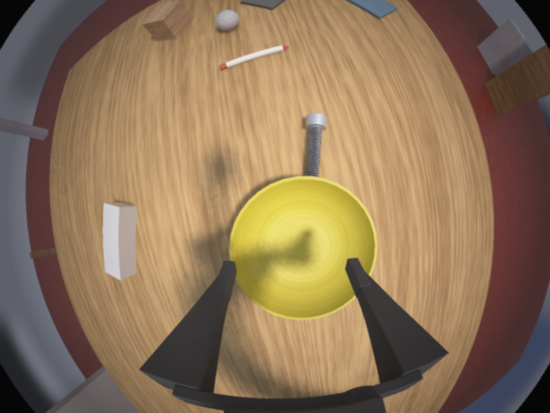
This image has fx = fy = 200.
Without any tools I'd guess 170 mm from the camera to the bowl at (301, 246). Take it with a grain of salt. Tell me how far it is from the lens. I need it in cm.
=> 23.2 centimeters
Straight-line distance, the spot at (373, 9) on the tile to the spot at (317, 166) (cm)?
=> 35.9 centimeters
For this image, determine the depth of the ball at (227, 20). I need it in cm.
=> 20.6 centimeters
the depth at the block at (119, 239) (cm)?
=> 22.1 centimeters
